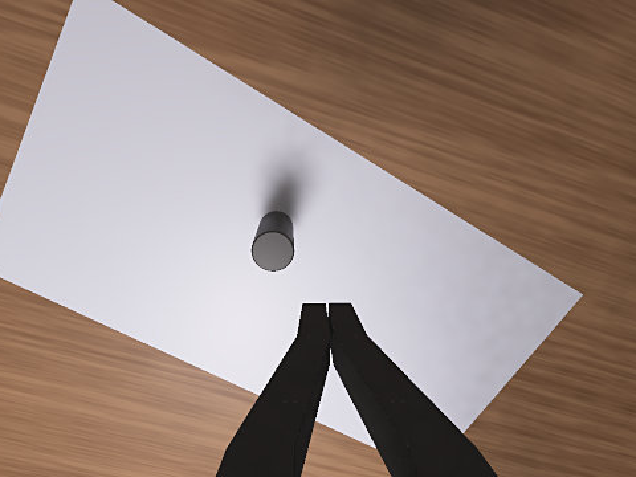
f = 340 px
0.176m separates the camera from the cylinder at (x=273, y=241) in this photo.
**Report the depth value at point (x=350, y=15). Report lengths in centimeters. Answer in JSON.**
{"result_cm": 19.7}

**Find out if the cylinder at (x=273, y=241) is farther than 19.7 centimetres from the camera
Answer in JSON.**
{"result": false}

